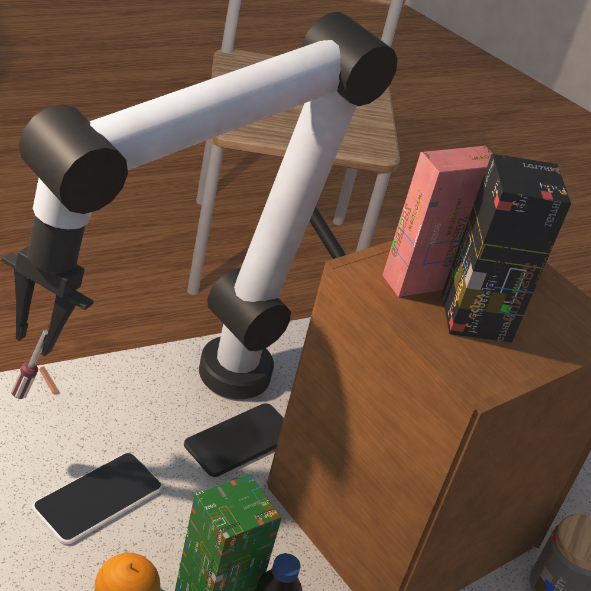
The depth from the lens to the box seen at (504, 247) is 114.2 centimeters.
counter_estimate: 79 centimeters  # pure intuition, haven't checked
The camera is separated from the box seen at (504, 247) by 114.2 centimeters.
